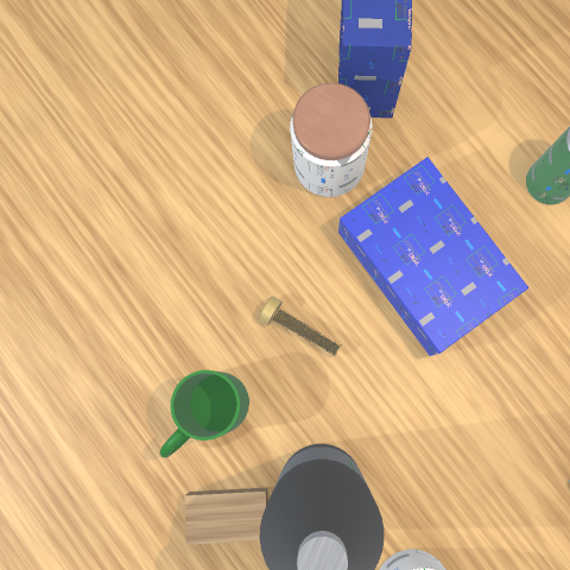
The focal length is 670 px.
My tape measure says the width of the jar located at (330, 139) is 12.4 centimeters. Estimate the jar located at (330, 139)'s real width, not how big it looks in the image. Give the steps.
True size ≈ 12.4 cm (your figure)
No estimate is needed, so the answer is 12.4 cm.
